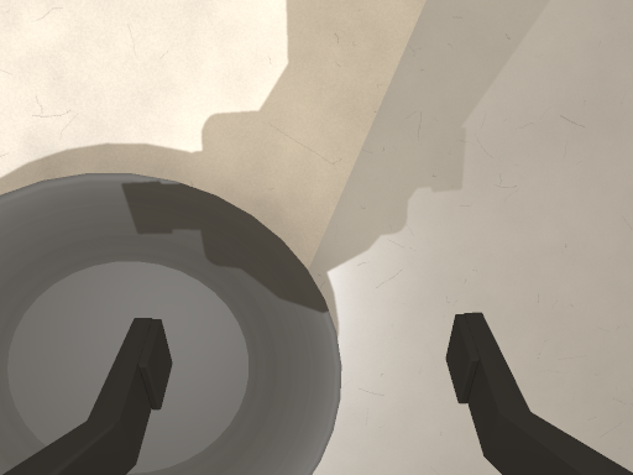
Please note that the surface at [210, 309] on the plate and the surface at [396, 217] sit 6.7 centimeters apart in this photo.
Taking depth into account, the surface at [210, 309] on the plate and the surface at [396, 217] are 6.7 centimeters apart.
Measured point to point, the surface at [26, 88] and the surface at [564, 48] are 16.4 centimeters apart.
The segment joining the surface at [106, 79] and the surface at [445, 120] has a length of 10.3 centimeters.
